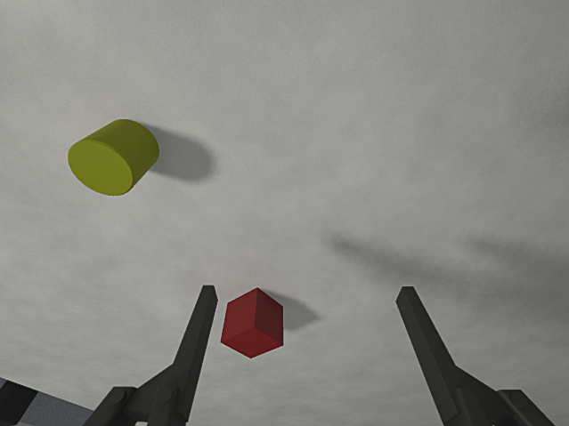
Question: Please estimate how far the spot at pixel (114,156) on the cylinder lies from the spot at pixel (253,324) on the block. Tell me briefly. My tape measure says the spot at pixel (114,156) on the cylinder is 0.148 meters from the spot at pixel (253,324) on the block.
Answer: 0.148 meters

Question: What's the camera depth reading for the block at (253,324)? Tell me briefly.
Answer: 0.198 meters from the camera.

